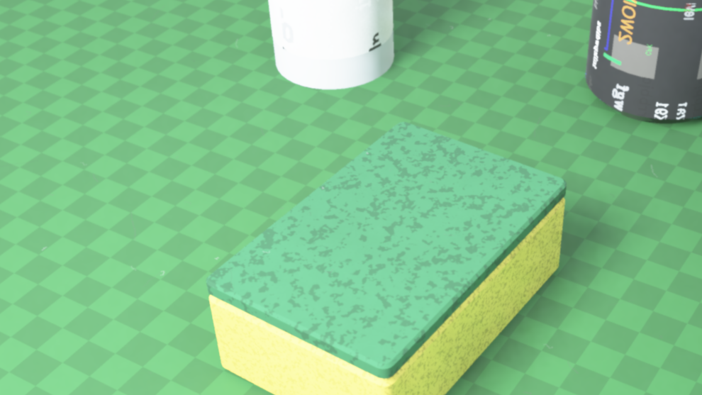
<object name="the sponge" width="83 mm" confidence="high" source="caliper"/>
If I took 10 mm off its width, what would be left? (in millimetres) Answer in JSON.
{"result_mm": 73}
